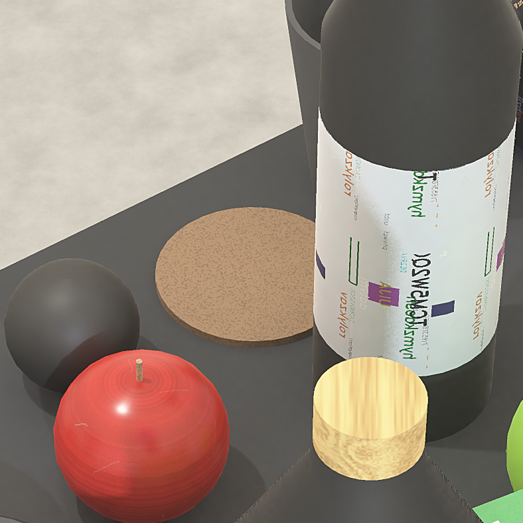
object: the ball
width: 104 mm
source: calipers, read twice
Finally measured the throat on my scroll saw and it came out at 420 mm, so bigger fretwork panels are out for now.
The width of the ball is 104 mm.
